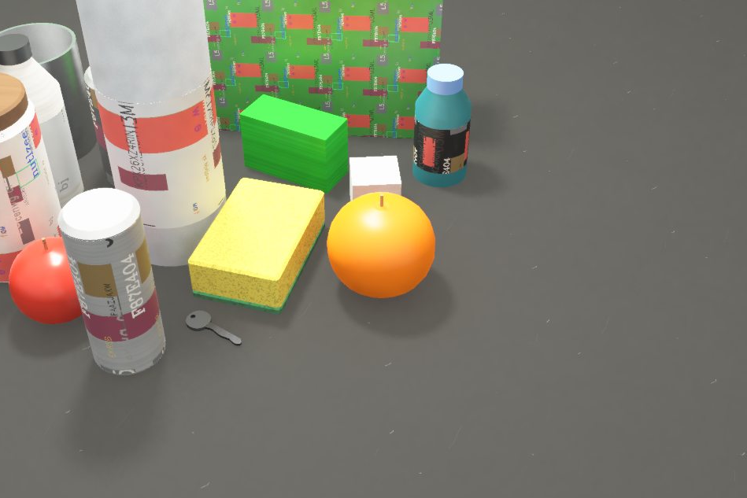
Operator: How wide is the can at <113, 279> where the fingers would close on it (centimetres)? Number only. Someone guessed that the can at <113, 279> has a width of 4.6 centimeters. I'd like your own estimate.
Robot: 5.1
